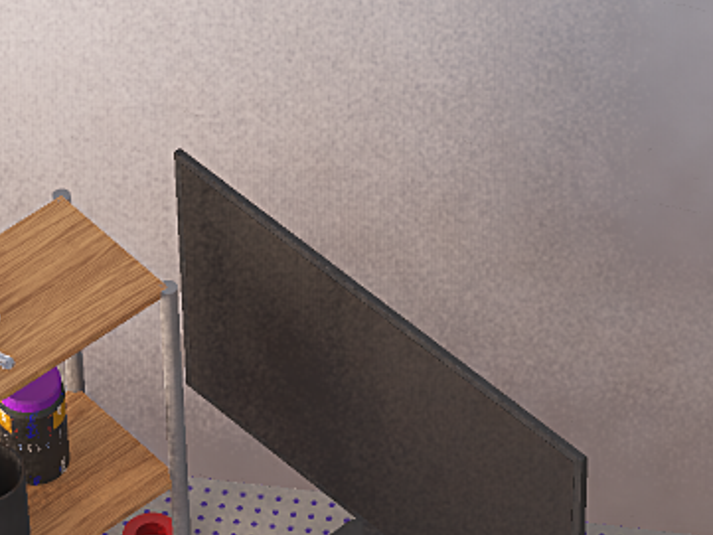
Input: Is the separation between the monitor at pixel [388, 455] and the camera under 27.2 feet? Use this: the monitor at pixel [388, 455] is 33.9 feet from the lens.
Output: no
